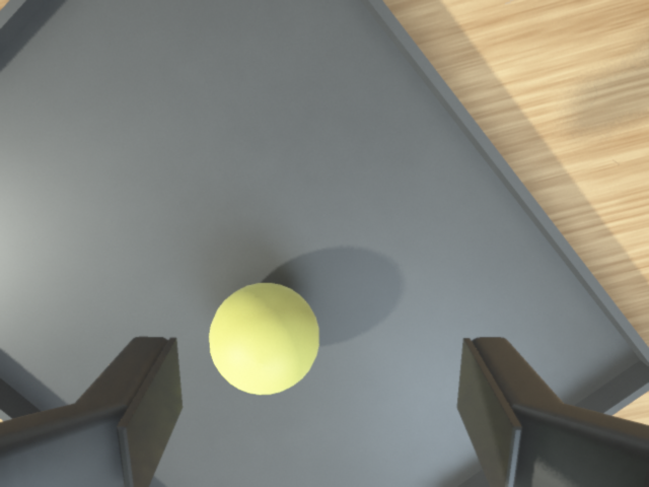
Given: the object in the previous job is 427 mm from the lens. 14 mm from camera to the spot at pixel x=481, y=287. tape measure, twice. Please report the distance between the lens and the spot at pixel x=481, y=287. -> About 223 mm, going by the photo. Is 14 mm a typo?
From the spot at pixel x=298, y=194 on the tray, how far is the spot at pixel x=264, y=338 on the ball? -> 60 mm.
